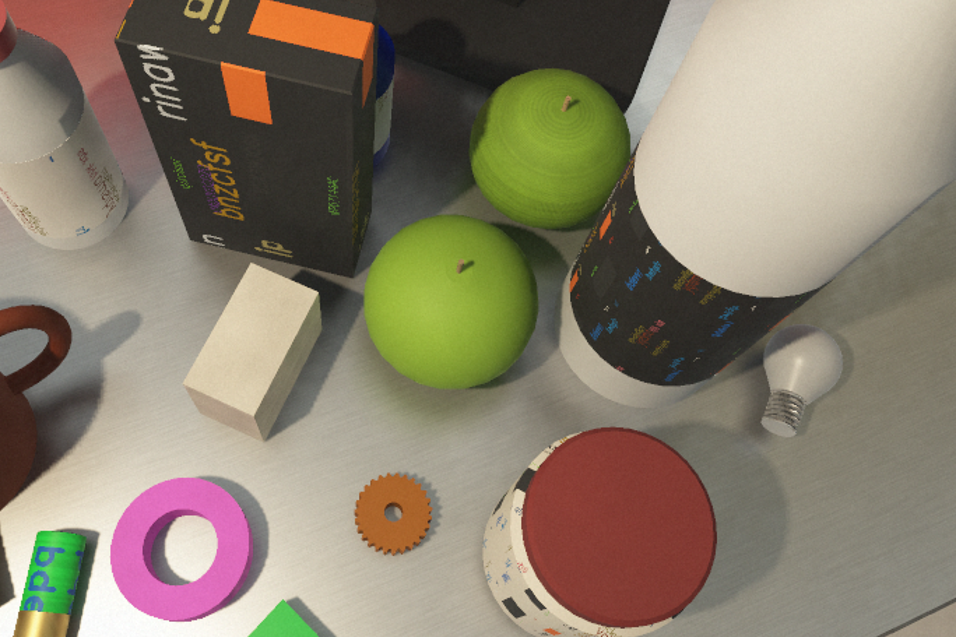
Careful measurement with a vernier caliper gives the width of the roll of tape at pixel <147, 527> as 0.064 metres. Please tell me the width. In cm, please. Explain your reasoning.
Real size = 6.4 cm (as stated)
No estimate is needed, so the answer is 6.4 cm.
